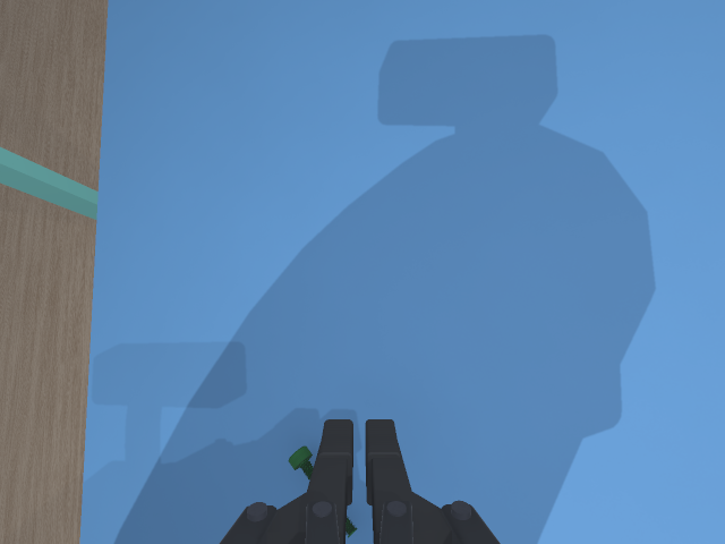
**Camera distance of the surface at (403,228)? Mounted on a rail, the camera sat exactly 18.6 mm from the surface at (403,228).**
I think there's been a mix-up: it looks like 18.6 cm, not 18.6 mm.

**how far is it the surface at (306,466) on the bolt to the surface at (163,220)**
About 16.1 cm.

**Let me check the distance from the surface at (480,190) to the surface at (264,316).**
About 12 cm.

